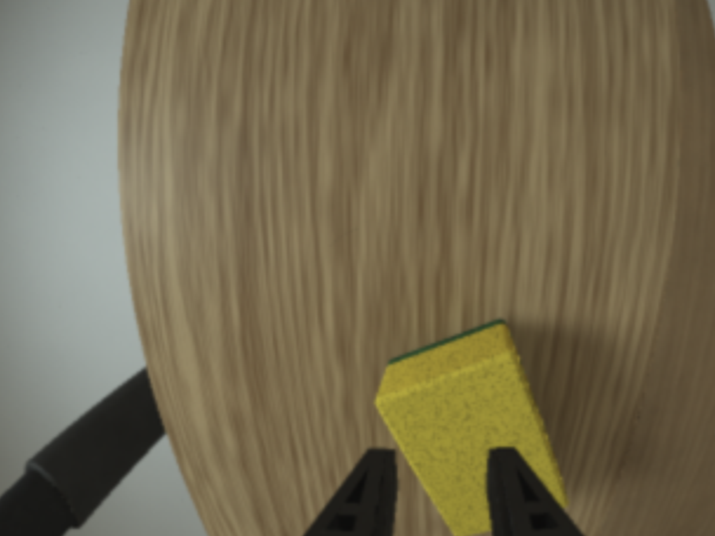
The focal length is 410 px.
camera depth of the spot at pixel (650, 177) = 15cm
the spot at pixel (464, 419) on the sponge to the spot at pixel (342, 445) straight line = 9.3cm
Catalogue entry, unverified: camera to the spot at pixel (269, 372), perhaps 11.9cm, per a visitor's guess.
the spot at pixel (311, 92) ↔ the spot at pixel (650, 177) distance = 16.1cm
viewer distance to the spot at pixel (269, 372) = 21.8cm
